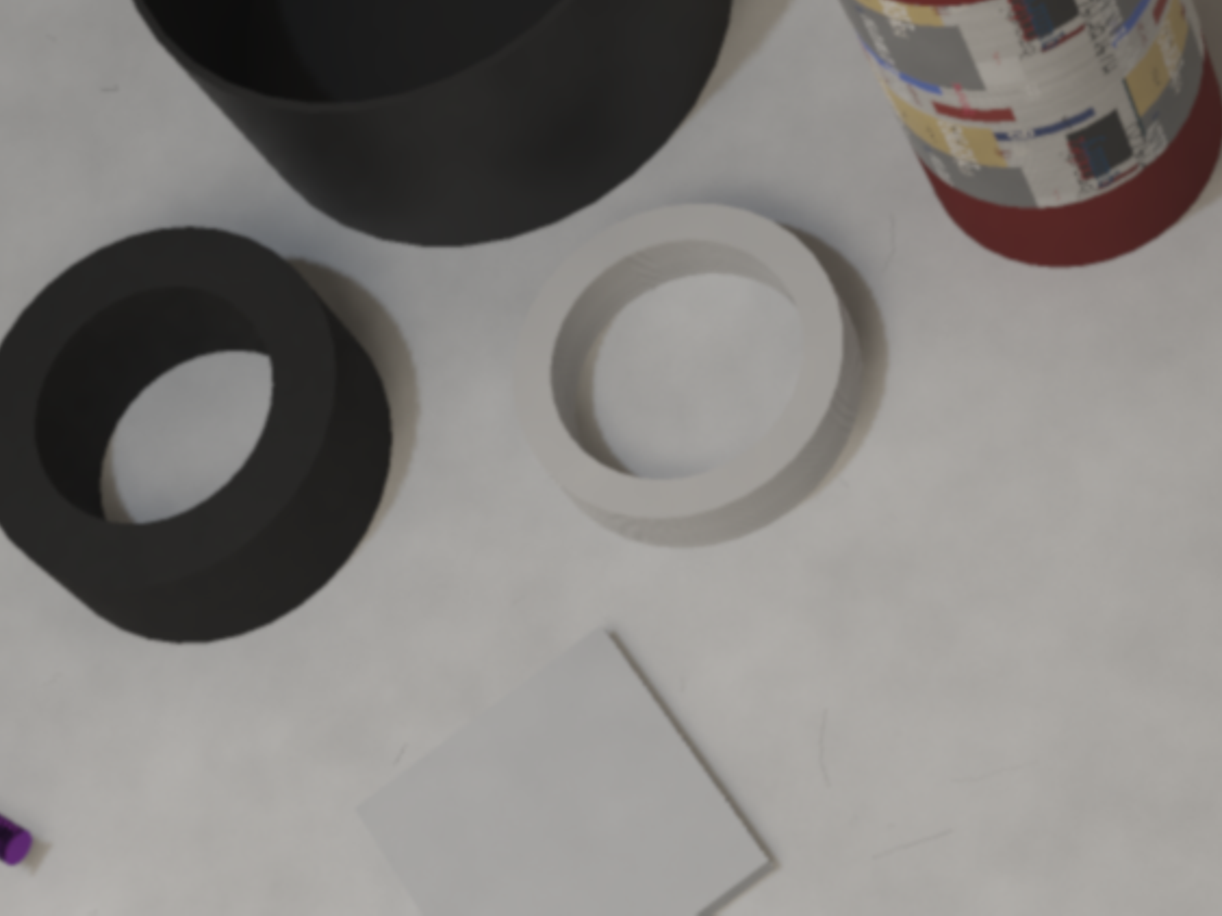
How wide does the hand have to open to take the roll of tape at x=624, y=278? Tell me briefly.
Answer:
I'd estimate 9.7 centimetres.
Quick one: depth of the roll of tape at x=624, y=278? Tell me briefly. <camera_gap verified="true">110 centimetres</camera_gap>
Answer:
It's 110 centimetres away.
